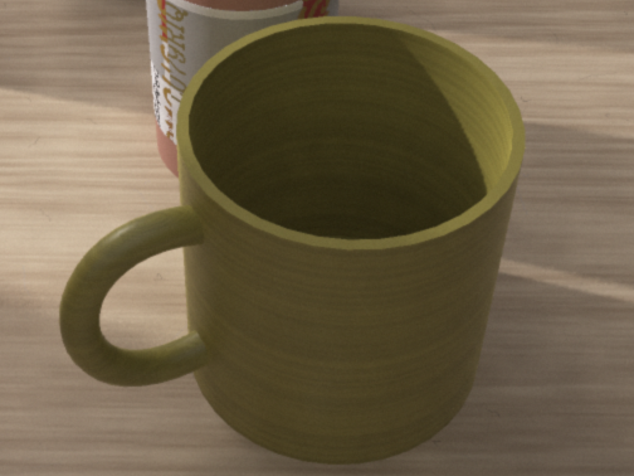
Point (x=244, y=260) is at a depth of 0.289 meters.
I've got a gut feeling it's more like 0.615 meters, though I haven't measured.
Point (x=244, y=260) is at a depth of 0.289 meters.
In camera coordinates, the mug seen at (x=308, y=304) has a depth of 0.29 meters.
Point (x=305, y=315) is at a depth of 0.293 meters.
